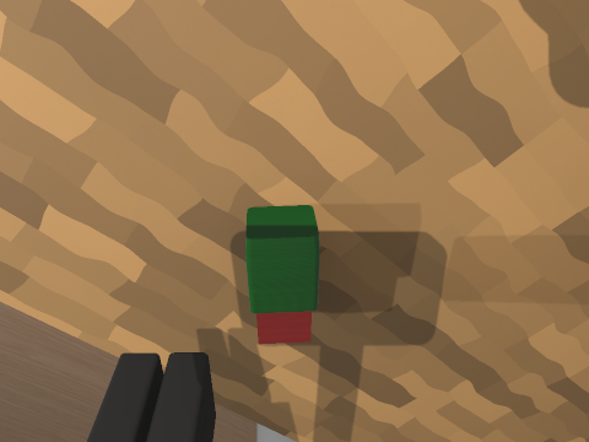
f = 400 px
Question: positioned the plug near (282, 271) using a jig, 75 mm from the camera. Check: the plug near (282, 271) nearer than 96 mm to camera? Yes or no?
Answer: Yes.

